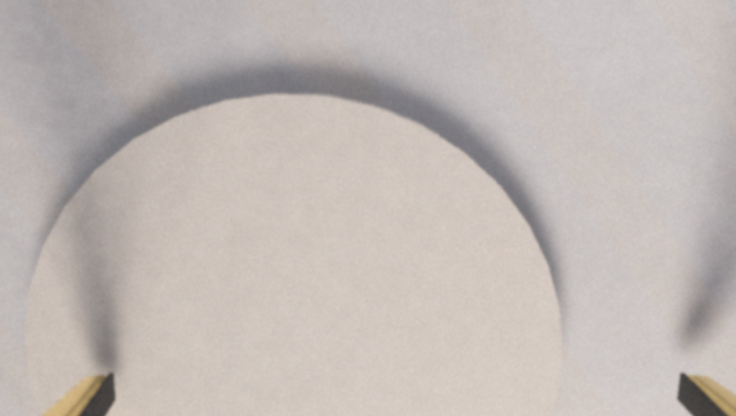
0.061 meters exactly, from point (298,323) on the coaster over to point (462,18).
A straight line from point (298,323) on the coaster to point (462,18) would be 0.061 meters long.
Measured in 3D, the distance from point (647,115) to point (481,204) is 0.033 meters.
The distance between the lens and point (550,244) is 0.127 meters.
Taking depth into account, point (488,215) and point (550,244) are 0.015 meters apart.
